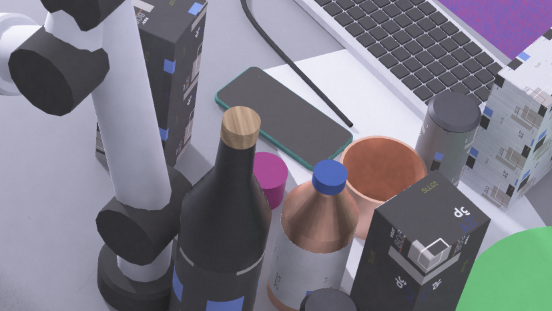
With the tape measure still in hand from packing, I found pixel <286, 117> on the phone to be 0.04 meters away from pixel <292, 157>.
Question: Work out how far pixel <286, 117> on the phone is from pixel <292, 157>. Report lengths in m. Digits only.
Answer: 0.04

